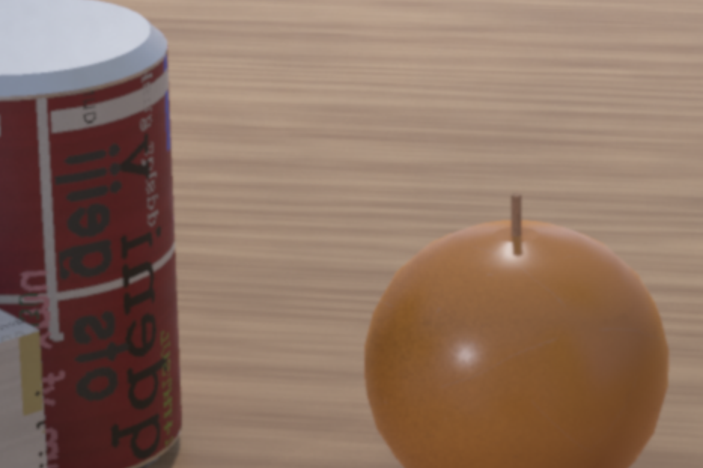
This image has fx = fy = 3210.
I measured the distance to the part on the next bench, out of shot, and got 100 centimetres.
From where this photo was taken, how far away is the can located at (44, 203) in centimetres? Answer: 76.5
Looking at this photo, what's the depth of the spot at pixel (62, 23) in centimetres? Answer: 79.6
